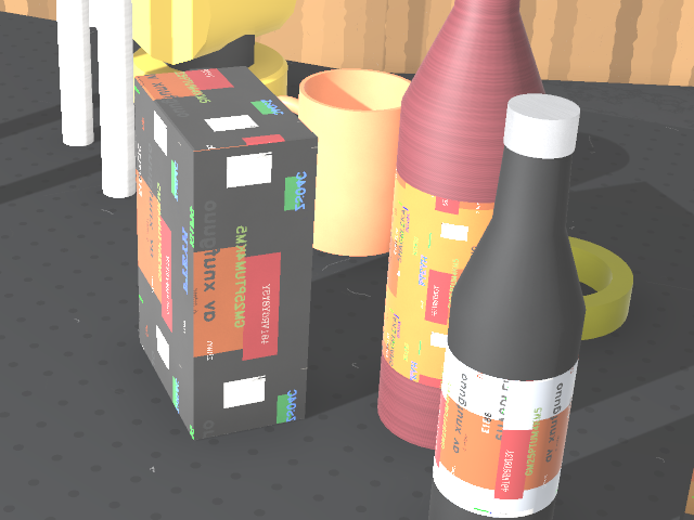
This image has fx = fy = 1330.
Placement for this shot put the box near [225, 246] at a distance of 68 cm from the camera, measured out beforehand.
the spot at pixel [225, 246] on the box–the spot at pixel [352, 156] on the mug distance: 23.6 cm
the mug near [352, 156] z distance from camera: 89.7 cm
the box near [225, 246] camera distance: 68 cm
